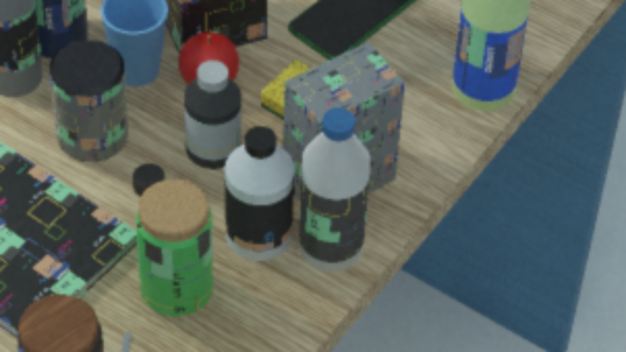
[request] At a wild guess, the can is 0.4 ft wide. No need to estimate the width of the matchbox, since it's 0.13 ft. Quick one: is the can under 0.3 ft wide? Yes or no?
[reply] yes
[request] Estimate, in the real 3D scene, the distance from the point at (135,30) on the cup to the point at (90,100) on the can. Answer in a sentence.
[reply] The 3D distance between the point at (135,30) on the cup and the point at (90,100) on the can comes to 0.6 ft.
